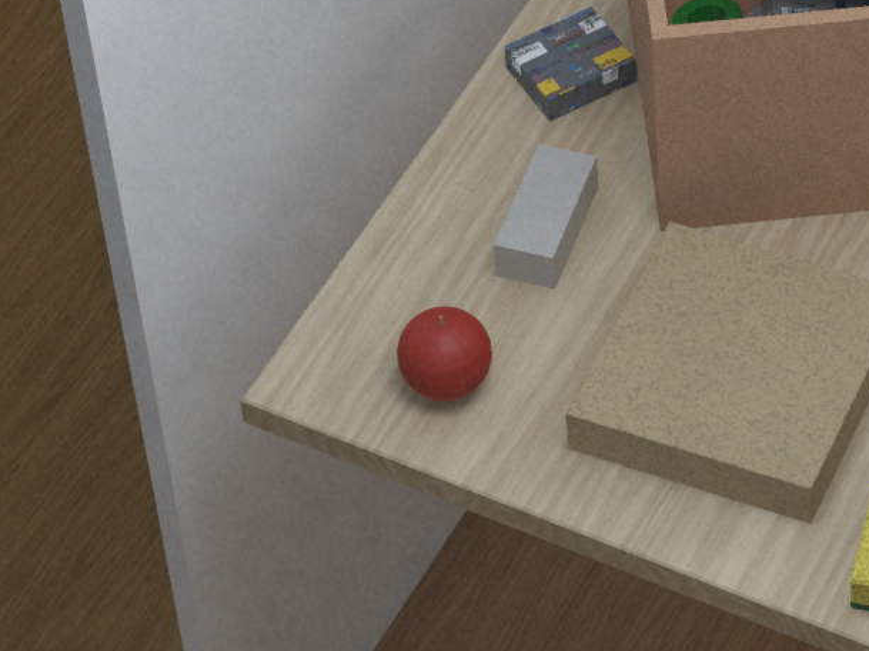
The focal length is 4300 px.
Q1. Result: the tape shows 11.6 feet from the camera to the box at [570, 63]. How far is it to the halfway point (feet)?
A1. 5.8 feet.

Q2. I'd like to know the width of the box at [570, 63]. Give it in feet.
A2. 0.3 feet.

